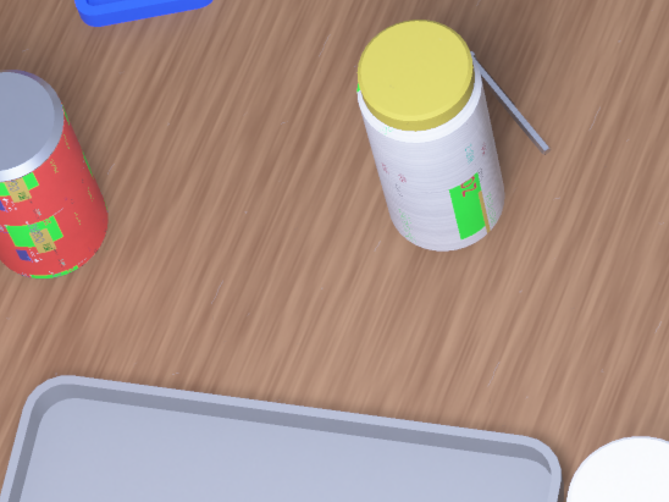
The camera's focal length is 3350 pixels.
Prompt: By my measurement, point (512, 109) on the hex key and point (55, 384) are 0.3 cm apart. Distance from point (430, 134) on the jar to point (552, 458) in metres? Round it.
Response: 0.2 m

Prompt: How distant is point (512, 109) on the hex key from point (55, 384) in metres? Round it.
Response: Roughly 0.3 m. The 0.3 cm figure must have the wrong number or unit.

